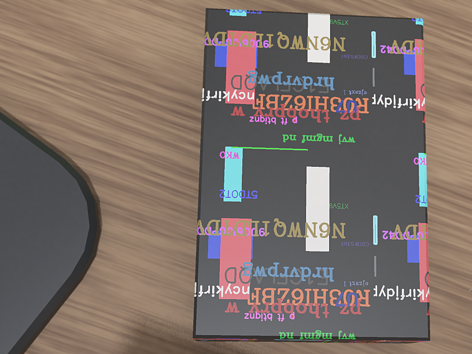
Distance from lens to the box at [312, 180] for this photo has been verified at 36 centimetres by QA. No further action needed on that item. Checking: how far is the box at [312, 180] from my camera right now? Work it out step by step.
Distance = 36.0 cm, as given
So the depth is 36.0 cm.
